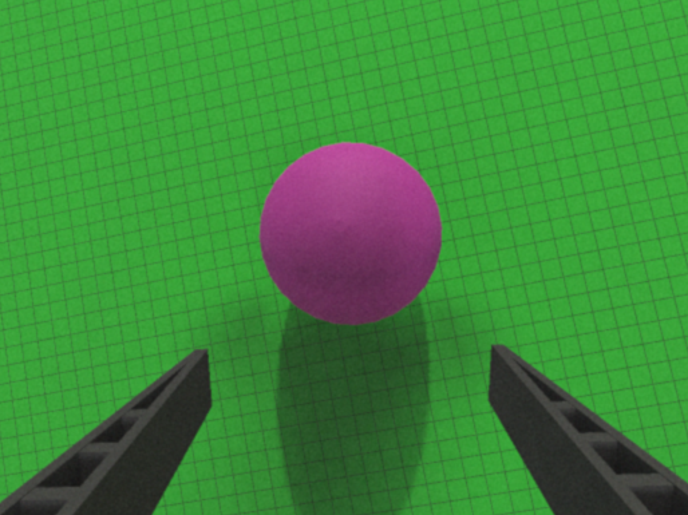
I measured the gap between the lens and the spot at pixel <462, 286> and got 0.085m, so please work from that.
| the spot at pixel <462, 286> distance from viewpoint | 0.085m |
